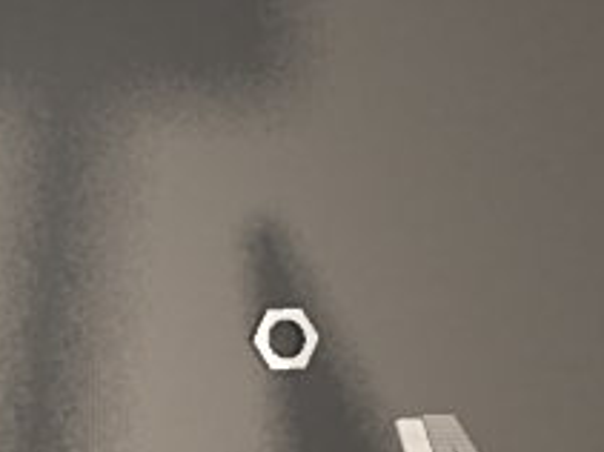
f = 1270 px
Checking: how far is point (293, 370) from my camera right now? Along the camera's viewing axis, point (293, 370) is 0.221 meters out.
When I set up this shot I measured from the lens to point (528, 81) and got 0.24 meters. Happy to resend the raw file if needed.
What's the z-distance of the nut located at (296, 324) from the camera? The z-distance from the camera to the nut located at (296, 324) is 0.219 meters.
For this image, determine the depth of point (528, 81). Measured from the camera, point (528, 81) is 0.24 meters away.
